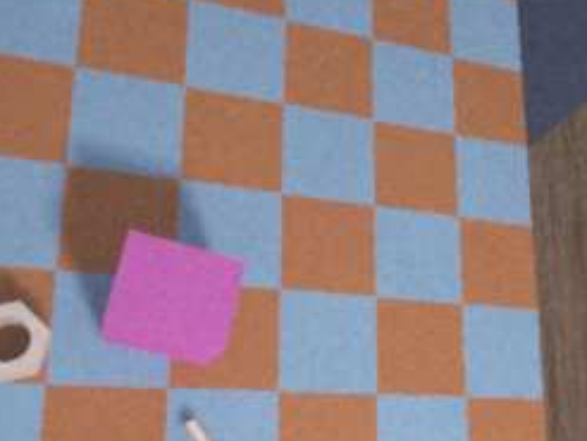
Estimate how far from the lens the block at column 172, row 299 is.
approx. 31.3 cm

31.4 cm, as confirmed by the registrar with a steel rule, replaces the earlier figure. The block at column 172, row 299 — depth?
31.4 cm

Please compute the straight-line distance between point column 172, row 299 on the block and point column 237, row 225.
approx. 8.8 cm

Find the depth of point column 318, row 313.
approx. 38.7 cm

